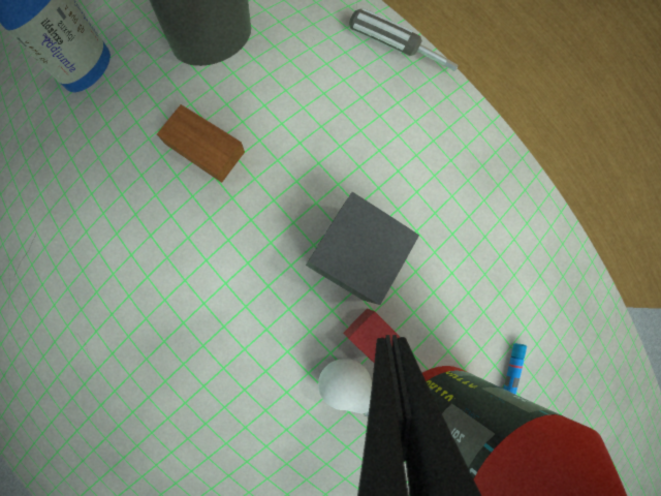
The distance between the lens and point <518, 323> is 224 mm.
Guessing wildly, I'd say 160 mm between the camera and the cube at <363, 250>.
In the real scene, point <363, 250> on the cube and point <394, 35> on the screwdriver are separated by 169 mm, point to point.
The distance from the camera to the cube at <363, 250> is 172 mm.
